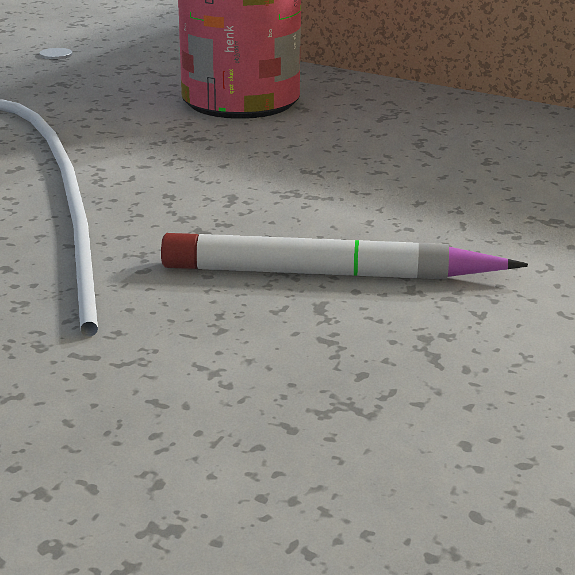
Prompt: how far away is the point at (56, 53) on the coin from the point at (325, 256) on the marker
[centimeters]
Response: roughly 35.1 cm

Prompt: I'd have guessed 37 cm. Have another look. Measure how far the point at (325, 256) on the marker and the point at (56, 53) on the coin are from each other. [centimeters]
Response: roughly 35.1 cm

